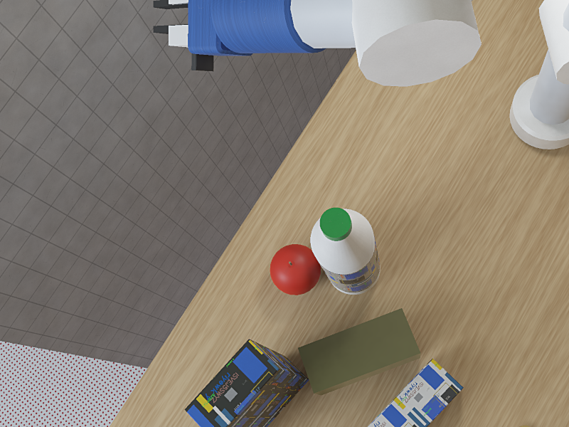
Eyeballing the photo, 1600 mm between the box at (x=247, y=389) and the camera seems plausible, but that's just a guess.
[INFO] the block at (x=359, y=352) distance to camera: 723 mm
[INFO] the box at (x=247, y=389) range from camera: 609 mm
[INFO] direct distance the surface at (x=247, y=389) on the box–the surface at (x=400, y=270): 278 mm
